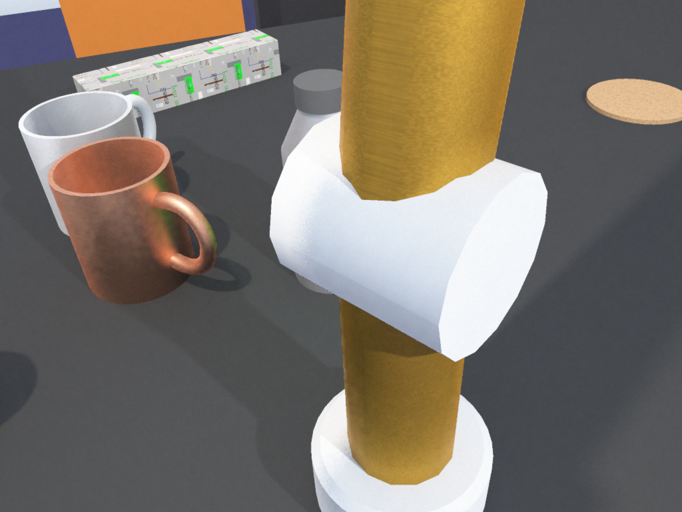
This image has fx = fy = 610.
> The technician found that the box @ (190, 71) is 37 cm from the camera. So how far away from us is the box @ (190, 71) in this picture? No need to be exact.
37 cm
